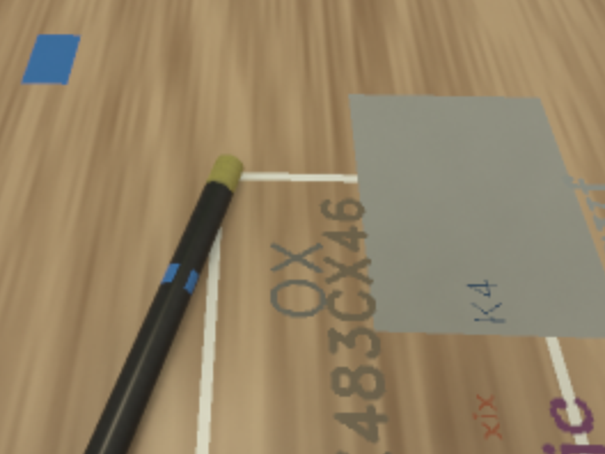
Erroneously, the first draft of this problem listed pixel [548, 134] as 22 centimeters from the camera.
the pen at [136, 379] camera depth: 13 centimeters
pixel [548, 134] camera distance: 20 centimeters
